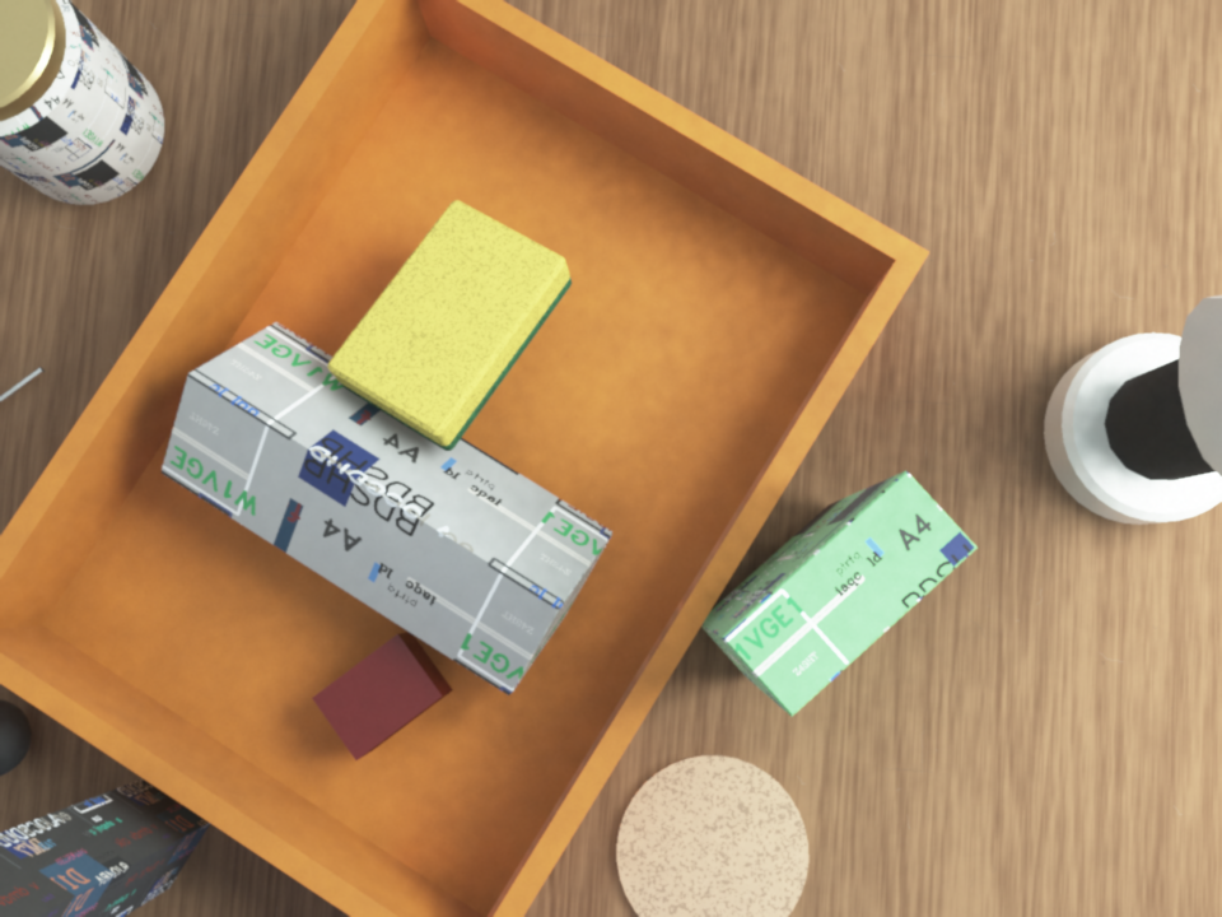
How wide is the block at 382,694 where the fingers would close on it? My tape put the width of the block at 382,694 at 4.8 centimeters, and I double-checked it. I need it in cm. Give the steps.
Physical size = 4.8 cm (given)
Answer: 4.8 cm
